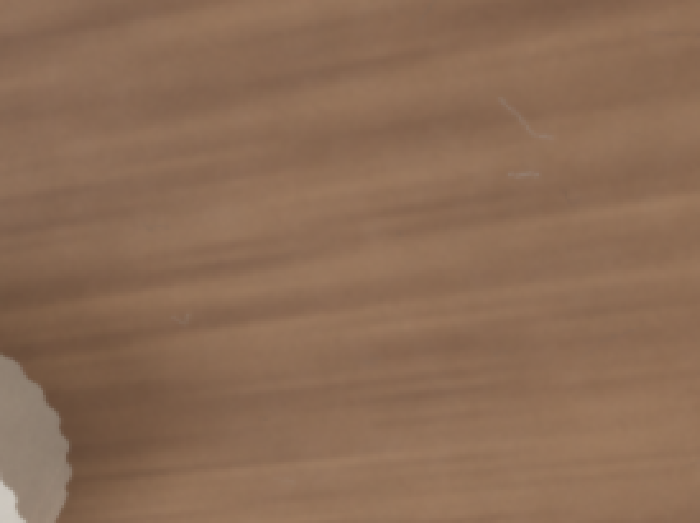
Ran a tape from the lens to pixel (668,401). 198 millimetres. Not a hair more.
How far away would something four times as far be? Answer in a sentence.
That would be 792 millimetres.
